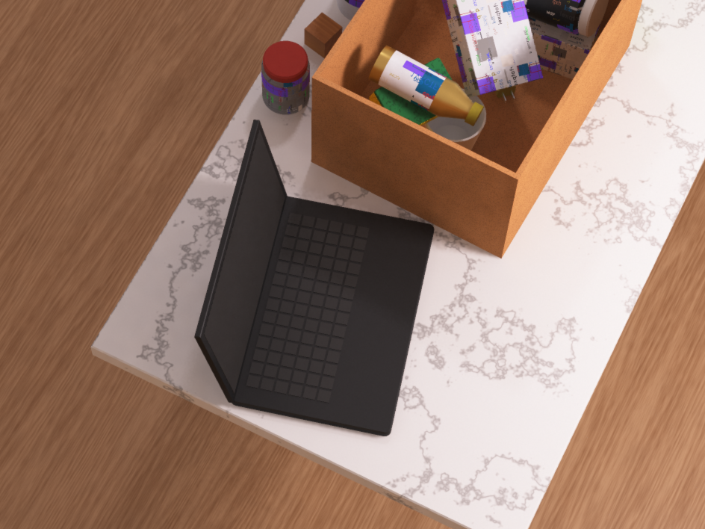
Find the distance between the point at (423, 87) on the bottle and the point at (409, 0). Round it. ~23 cm.
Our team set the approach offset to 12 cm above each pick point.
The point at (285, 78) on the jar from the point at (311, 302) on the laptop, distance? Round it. ~31 cm.
